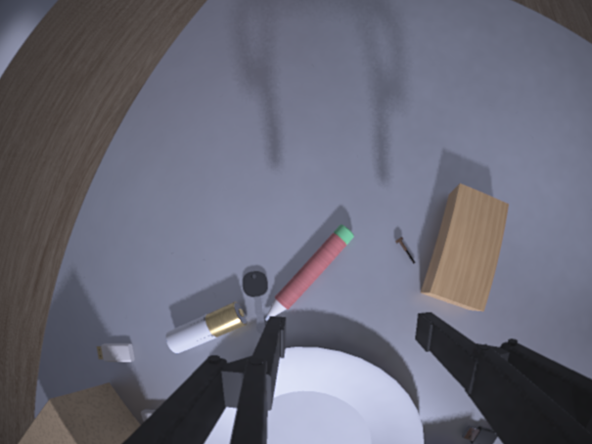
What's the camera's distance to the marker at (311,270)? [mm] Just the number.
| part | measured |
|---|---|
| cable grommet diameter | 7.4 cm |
226
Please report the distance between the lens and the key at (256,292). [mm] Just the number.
239
